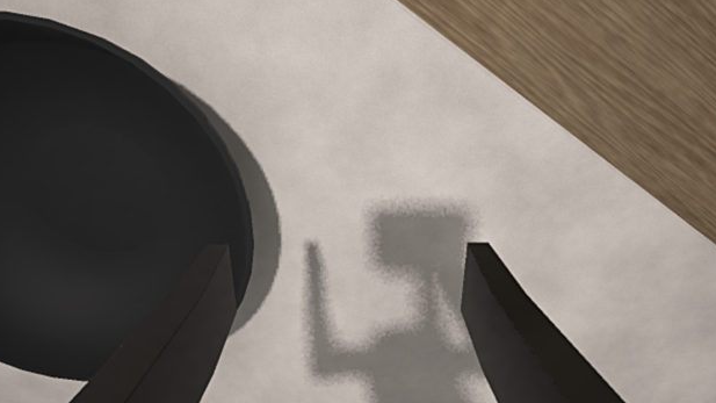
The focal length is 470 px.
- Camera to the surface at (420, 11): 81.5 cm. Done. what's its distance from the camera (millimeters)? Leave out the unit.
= 815
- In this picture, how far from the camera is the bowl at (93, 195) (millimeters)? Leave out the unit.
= 206
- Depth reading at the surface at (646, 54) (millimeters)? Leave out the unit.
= 846
